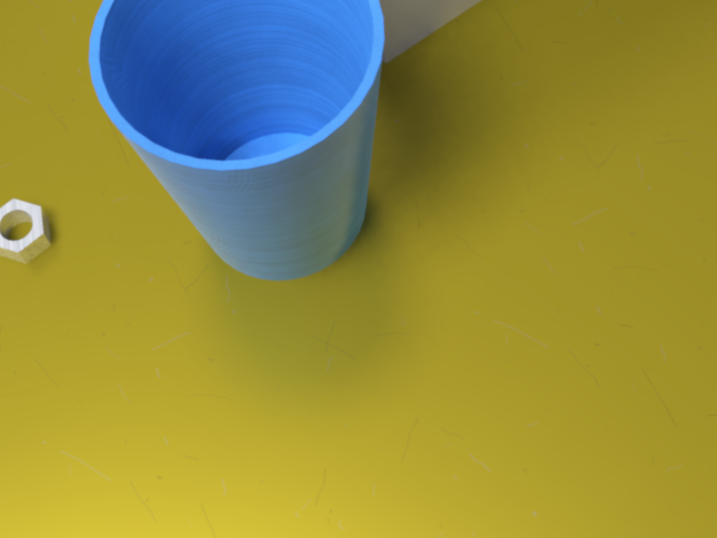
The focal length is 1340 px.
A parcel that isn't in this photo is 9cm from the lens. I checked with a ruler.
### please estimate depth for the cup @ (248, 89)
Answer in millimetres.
476

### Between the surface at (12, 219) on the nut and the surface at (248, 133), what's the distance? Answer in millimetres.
92

